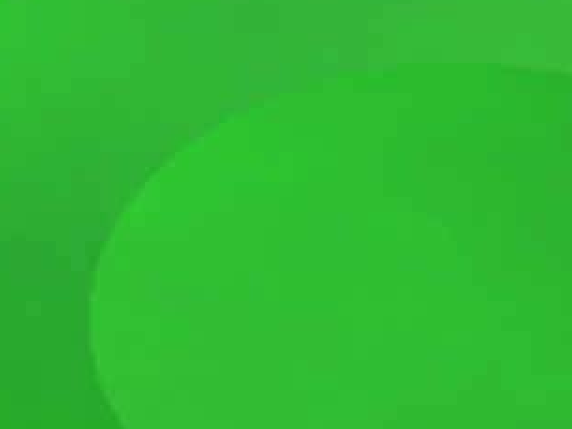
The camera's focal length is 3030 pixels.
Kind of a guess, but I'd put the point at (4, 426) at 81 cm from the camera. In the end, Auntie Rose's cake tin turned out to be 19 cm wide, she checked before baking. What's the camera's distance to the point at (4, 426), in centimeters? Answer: 60.9 cm
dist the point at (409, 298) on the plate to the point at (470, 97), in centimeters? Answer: 6.6 cm
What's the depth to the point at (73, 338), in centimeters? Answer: 63.5 cm
